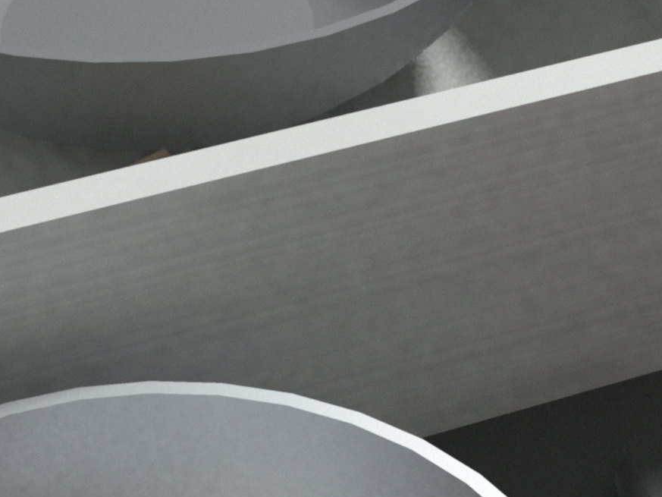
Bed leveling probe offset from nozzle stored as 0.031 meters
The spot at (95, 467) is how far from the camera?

Around 0.41 meters.

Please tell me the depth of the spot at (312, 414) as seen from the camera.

Approximately 0.402 meters.

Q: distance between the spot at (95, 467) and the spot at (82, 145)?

roughly 0.119 meters

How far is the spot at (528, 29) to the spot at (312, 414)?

That's roughly 0.198 meters.

